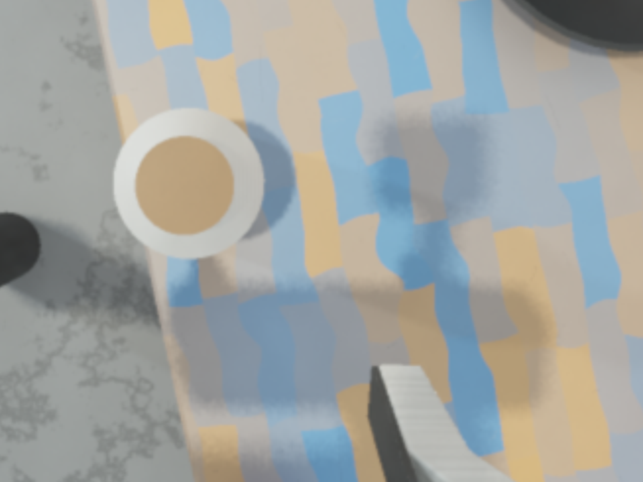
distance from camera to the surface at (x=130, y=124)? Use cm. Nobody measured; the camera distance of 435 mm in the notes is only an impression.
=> 36.4
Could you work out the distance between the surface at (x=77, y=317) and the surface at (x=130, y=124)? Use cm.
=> 78.7
